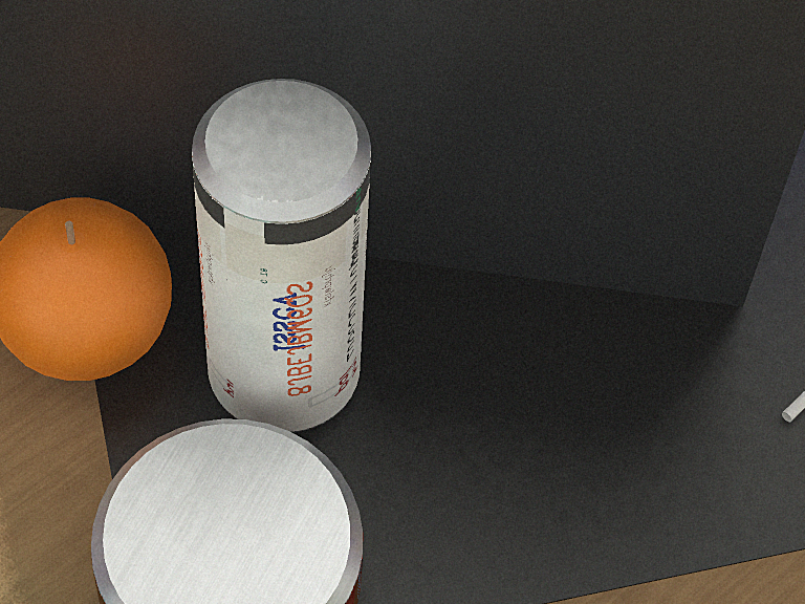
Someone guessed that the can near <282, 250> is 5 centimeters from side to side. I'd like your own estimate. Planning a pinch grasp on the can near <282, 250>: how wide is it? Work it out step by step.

Depth ≈ 58.7 cm
Edges: (199, 255), (365, 255)
Apparent size = 365 - 199 = 166 px
Focal length ≈ 1910 px
True size = depth * apparent size / focal length = 58.7 * 166 / 1910 = 5.1 cm
